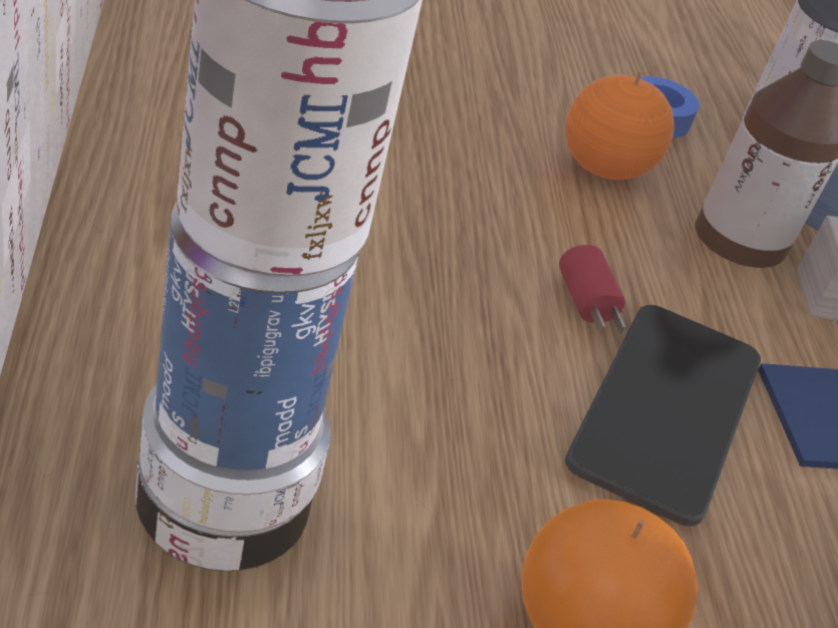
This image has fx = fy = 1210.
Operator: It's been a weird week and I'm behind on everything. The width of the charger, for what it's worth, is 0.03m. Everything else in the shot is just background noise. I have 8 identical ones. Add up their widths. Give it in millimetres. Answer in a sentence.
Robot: Going by the figure you gave, it's 240 mm.
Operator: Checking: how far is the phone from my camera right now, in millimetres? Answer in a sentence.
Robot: That's 740 mm.
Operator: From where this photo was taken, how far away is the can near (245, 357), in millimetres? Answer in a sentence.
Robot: The camera is 509 mm from the can near (245, 357).
